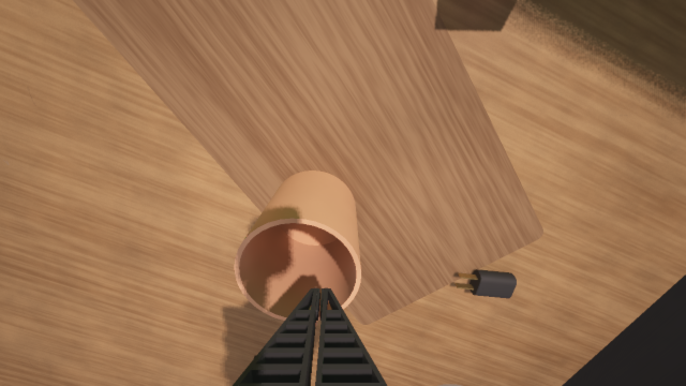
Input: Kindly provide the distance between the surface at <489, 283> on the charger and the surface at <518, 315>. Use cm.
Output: 8 cm
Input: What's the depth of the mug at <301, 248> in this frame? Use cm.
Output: 25.3 cm
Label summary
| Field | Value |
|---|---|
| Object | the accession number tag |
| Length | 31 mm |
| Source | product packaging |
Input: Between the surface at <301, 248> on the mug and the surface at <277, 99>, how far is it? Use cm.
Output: 13.4 cm
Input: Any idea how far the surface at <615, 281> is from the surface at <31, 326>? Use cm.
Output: 65.2 cm
